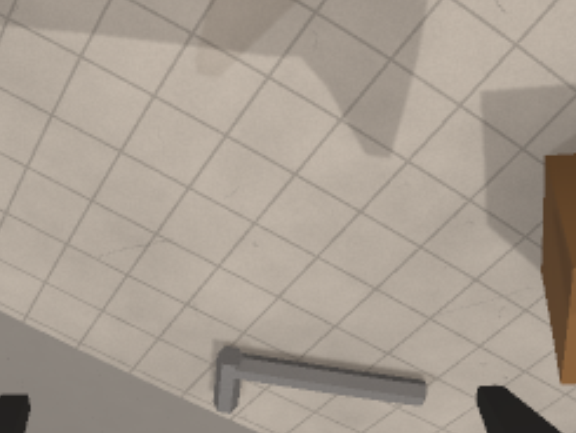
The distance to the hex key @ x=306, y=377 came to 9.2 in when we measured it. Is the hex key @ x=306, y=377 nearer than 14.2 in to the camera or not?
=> yes
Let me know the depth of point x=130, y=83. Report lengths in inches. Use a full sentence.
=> Point x=130, y=83 is at a depth of 7 in.
